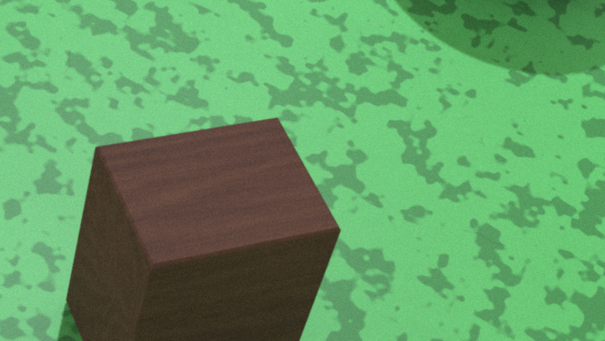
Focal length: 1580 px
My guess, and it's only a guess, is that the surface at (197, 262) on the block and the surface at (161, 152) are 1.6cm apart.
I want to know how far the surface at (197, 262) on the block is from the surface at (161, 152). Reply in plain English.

In the real scene, the surface at (197, 262) on the block and the surface at (161, 152) are separated by 3cm, point to point.

